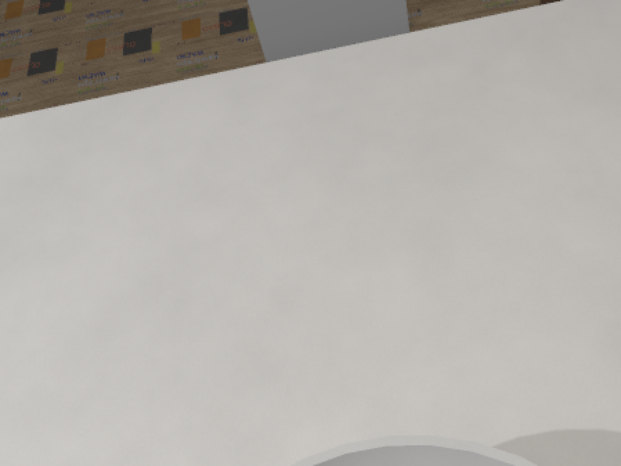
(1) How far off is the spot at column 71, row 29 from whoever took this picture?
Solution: 78.1 inches or so.
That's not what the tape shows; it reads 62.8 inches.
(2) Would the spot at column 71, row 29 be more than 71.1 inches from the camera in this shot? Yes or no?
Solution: No
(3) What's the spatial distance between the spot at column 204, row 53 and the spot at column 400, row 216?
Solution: Straight line: 50.1 inches.
